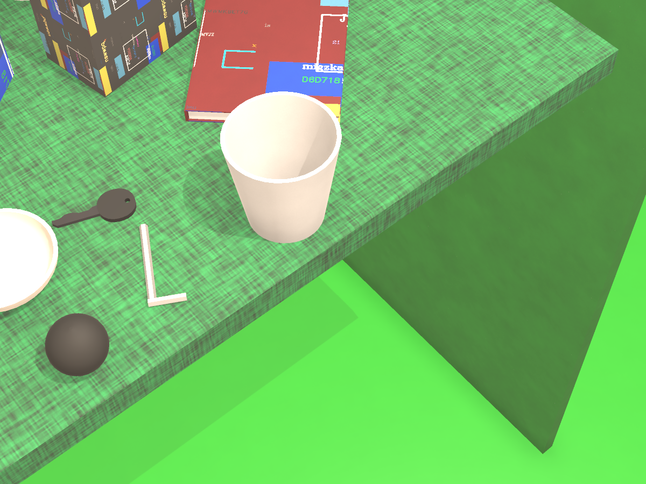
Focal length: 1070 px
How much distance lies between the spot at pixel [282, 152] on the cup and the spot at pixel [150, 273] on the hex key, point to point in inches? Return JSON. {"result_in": 4.9}
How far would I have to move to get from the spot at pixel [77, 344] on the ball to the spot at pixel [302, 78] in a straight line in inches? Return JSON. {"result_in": 11.2}
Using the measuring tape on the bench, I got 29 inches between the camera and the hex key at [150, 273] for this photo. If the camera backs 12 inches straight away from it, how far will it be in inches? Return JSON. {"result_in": 41}
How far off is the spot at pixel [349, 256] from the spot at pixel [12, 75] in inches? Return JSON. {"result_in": 39.9}
